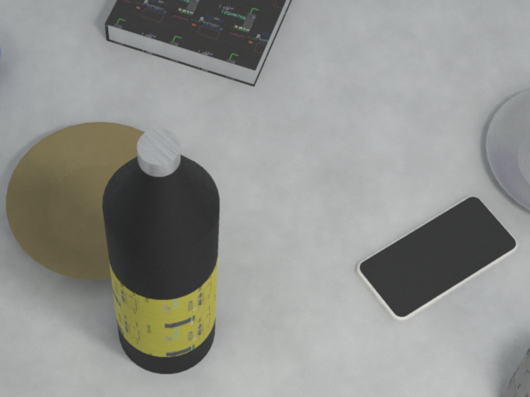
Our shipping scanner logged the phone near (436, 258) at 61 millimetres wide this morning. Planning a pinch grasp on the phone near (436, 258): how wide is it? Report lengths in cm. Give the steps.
Actual size = 6.1 cm, as given
There's nothing to calculate: the width is 6.1 cm.
